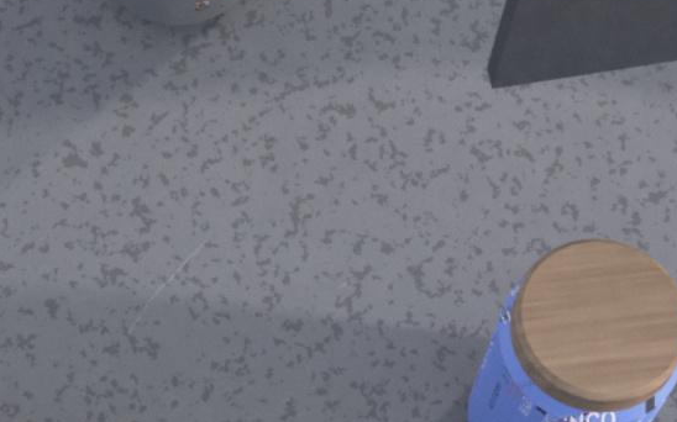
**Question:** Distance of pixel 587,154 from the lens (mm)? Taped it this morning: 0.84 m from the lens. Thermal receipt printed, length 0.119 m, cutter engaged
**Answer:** 840 millimeters

